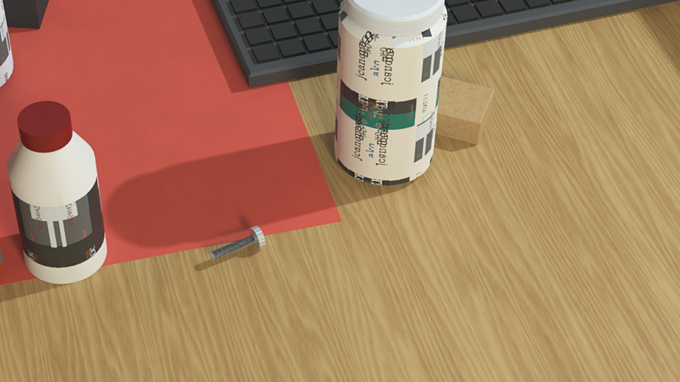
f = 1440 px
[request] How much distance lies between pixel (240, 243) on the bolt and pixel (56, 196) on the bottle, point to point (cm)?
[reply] I get 12.7 cm.
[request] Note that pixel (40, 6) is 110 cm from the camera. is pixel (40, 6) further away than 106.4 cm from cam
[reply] Yes.
